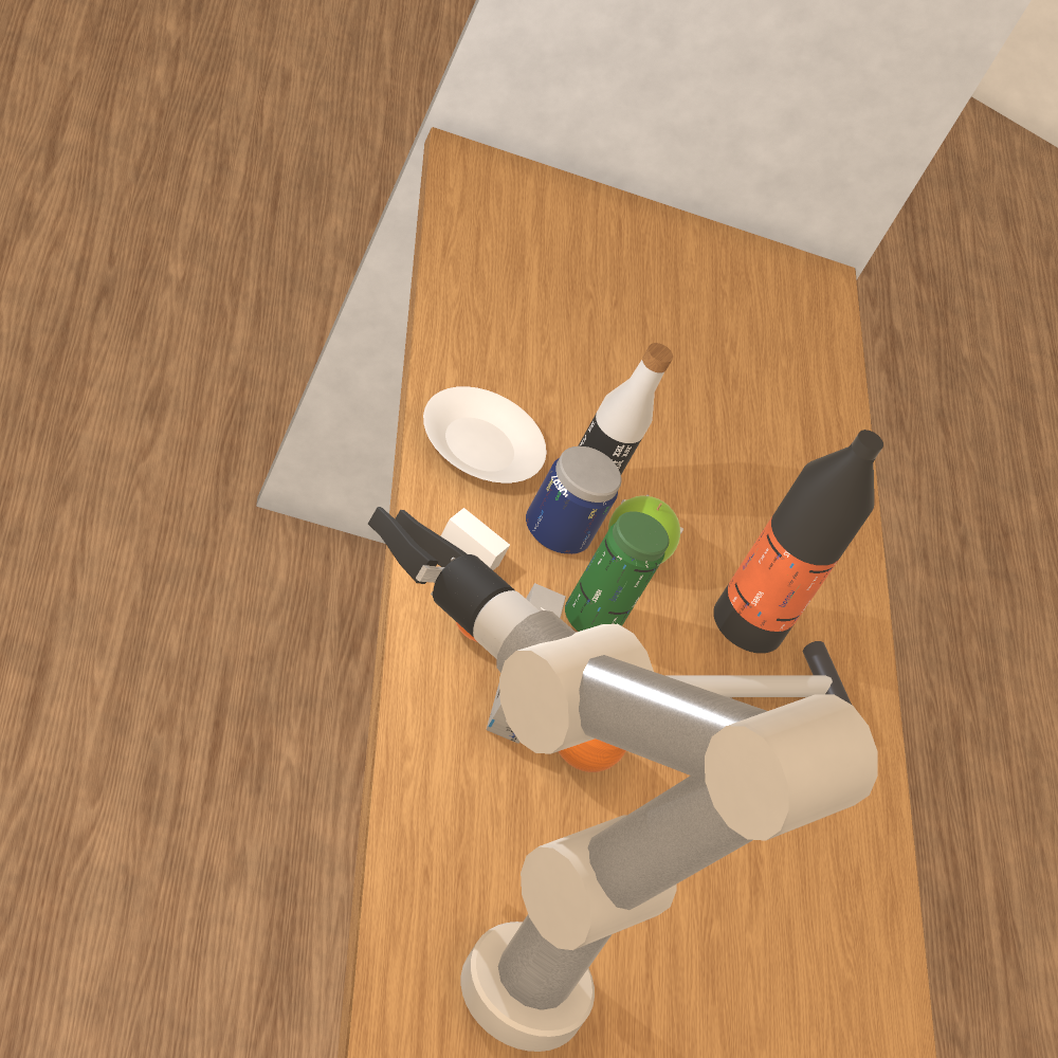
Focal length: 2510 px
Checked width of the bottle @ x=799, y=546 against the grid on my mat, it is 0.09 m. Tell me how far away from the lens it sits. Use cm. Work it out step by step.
Real span ≈ 9.0 cm (your figure)
Edge pixels: (772, 516), (837, 560)
Span in pixels = sqrt((837 - 772)^2 + (560 - 516)^2) = 78 px
Depth = focal length * real span / span in pixels = 2510 * 9.0 / 78 = 289.6 cm
